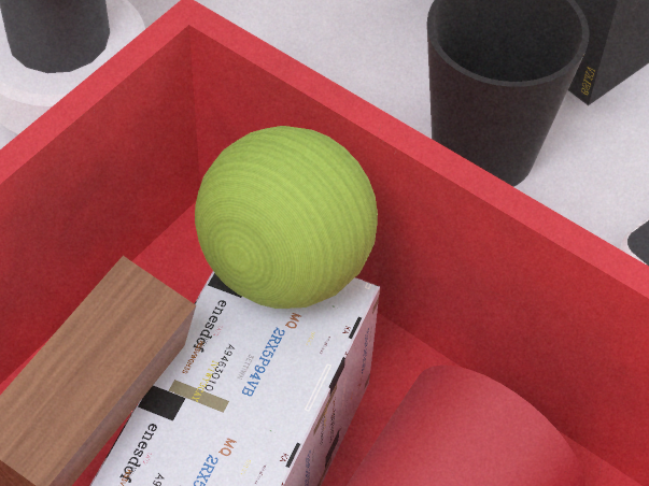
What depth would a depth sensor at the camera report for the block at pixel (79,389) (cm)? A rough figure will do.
47
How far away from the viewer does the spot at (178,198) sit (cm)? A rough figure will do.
64
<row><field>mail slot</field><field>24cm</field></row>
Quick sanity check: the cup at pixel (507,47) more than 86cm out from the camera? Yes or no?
no
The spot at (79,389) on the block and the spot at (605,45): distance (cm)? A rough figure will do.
34
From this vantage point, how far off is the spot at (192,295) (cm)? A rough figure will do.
63
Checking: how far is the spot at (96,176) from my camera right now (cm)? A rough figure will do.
57
